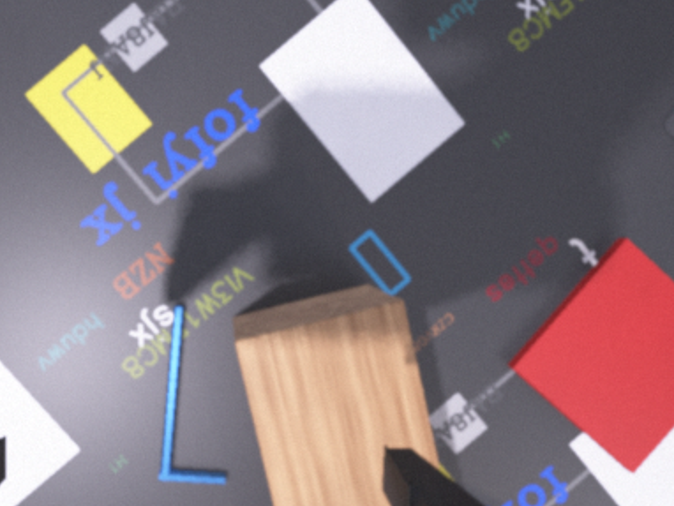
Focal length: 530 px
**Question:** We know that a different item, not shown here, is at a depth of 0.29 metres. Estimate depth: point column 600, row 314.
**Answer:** Along the camera's viewing axis, point column 600, row 314 is 0.245 metres out.

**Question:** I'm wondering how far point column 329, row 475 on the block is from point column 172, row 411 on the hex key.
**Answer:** The segment joining point column 172, row 411 on the hex key and point column 329, row 475 on the block has a length of 0.07 metres.

